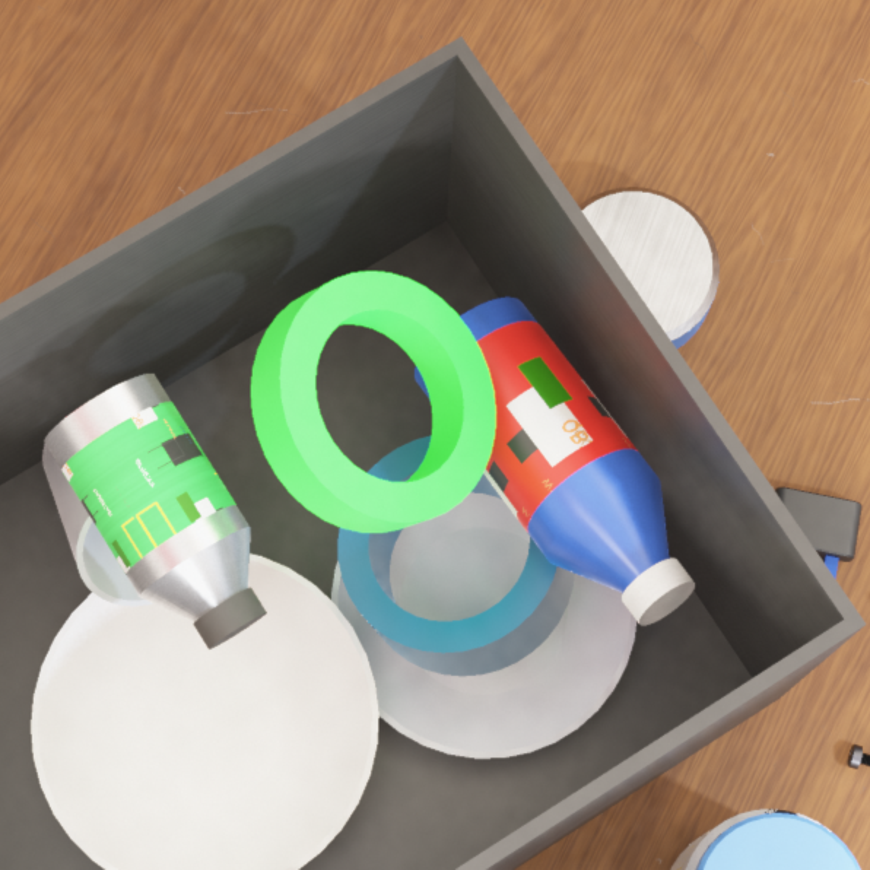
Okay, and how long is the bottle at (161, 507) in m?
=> 0.118
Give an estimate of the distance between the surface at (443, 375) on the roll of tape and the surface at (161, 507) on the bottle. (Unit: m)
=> 0.137
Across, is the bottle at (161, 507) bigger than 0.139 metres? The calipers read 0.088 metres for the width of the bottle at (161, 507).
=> no
